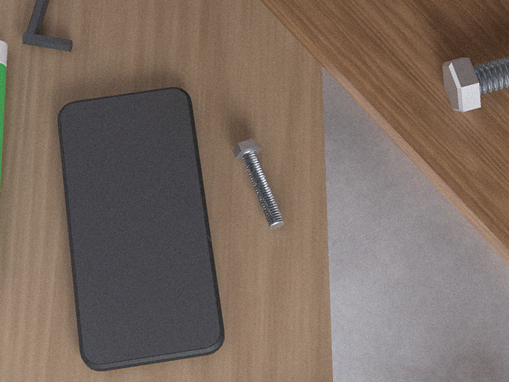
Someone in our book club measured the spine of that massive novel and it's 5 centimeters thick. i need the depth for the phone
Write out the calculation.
True size ≈ 6.8 cm
Edges: (69, 238), (208, 219)
Size in pixels = √((208 − 69)² + (238 − 219)²) = 140 px
Focal length ≈ 1280 px
Distance = focal length × true size / size in pixels = 1280 × 6.8 / 140 = 62.2 cm
